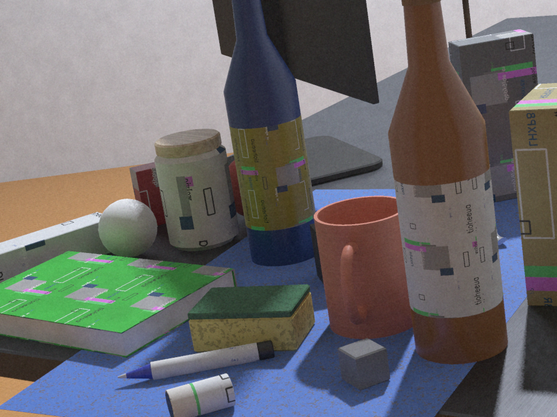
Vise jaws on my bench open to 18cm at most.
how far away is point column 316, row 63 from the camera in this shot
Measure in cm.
~144.3 cm
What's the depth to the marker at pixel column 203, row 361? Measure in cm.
~98.1 cm
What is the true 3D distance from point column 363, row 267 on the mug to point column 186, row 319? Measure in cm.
~21.1 cm
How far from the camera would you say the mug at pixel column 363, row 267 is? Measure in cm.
~98.2 cm
